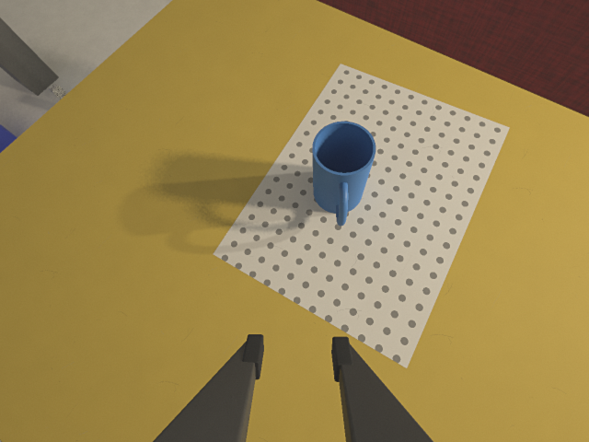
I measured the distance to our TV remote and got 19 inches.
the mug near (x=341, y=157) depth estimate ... 17 inches
